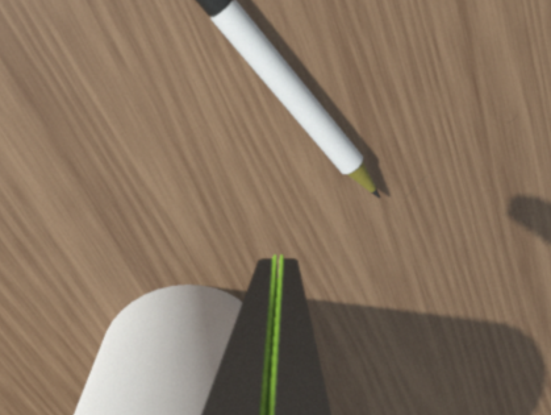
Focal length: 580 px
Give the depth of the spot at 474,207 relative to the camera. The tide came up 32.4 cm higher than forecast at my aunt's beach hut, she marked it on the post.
roughly 22.7 cm
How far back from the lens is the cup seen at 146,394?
roughly 16.2 cm
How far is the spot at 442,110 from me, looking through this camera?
roughly 20.6 cm
